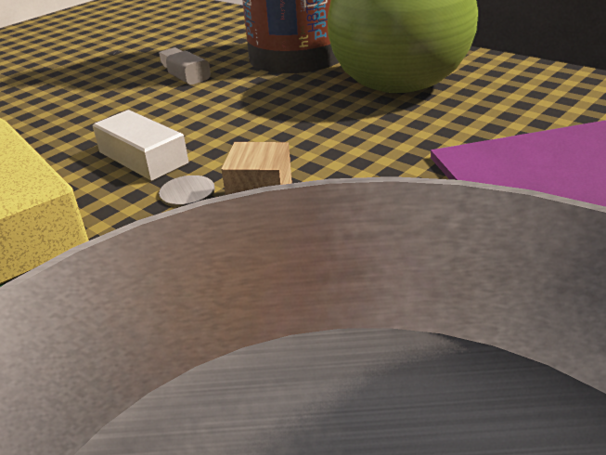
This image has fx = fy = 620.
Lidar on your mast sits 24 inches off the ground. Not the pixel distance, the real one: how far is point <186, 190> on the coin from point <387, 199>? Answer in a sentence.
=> Measured point to point, point <186, 190> on the coin and point <387, 199> are 4.7 inches apart.
